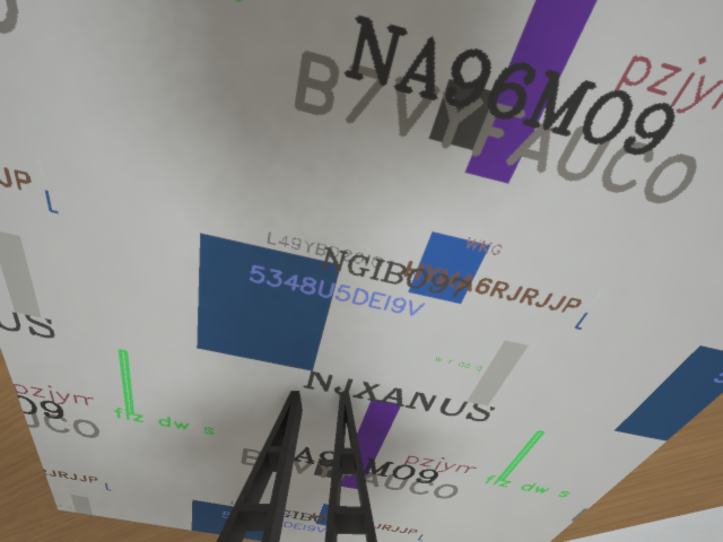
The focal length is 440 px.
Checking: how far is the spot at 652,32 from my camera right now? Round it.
Around 8 centimetres.
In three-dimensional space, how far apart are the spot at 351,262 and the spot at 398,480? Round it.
Around 10 centimetres.
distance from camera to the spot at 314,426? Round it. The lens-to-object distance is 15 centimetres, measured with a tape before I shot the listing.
15 centimetres.
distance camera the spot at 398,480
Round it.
Around 17 centimetres.
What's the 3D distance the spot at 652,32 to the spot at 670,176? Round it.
Around 3 centimetres.
